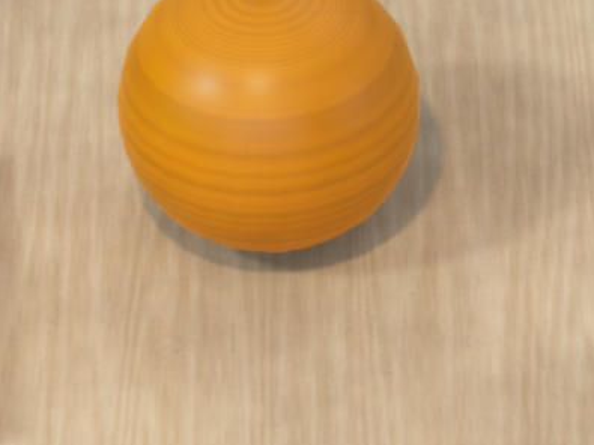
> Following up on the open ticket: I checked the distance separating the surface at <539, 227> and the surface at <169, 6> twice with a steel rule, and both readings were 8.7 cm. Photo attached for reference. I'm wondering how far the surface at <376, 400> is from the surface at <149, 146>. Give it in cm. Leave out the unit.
6.6
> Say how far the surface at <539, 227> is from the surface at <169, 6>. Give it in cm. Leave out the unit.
8.7
